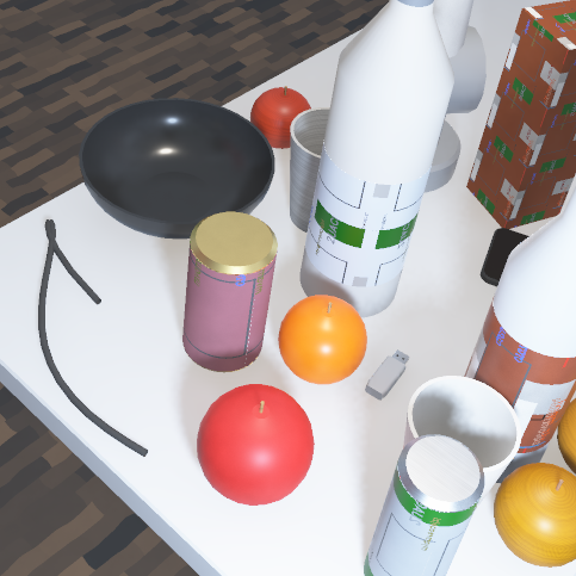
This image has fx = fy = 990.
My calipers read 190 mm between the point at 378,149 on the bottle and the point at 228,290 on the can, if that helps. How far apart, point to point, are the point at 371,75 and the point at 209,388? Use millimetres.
349 mm

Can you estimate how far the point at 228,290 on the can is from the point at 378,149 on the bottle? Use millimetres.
The stated value is 190 mm.

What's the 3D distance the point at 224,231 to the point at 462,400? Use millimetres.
I get 263 mm.

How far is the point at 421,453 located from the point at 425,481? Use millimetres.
23 mm

